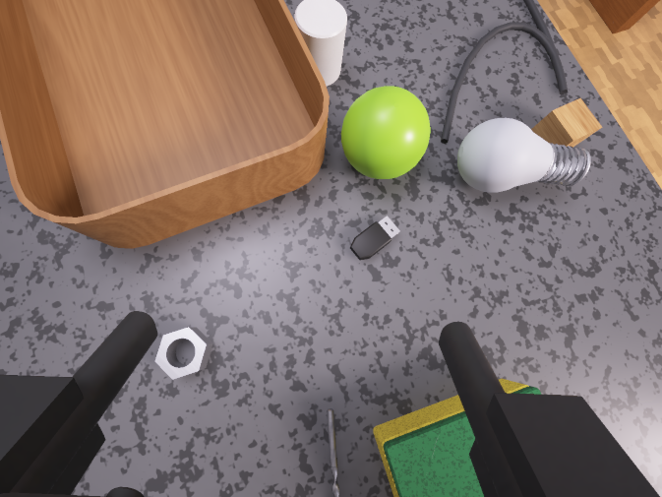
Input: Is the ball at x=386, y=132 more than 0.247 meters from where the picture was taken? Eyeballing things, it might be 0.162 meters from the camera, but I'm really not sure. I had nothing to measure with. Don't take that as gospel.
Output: no
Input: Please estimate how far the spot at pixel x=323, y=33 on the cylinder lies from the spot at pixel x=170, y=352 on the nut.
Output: 0.22 meters
